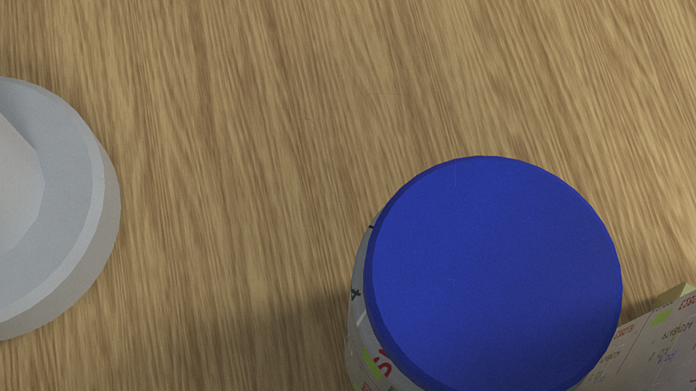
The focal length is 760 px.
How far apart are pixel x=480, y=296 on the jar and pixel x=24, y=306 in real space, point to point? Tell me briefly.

They're about 200mm apart.

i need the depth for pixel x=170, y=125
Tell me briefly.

The camera is 372mm from pixel x=170, y=125.

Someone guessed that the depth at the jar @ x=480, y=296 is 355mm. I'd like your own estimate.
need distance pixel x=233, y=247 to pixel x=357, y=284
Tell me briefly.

The distance is about 144mm.

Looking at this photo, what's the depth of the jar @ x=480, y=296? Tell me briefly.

Around 200mm.

